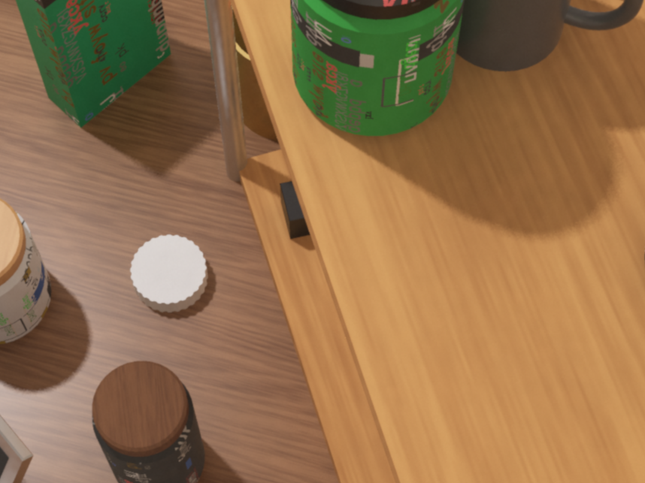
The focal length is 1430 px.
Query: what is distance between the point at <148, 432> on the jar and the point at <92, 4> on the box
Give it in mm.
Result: 317 mm
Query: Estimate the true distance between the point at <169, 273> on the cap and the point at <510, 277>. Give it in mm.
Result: 376 mm
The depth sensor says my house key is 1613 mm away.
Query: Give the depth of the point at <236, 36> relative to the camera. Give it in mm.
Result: 1075 mm
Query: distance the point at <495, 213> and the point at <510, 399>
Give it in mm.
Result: 102 mm
